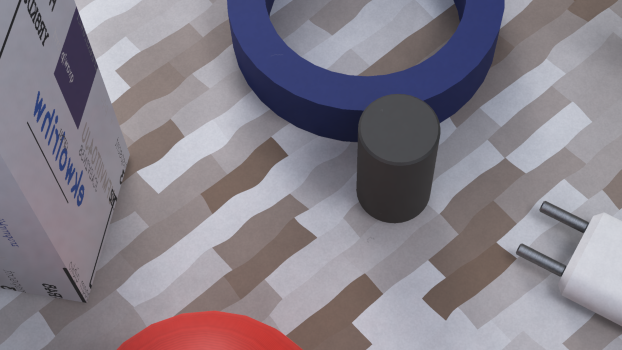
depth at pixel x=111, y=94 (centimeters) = 43.1
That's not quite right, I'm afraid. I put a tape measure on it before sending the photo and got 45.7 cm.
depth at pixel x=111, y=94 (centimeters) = 45.7
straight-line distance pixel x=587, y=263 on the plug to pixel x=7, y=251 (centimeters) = 20.4
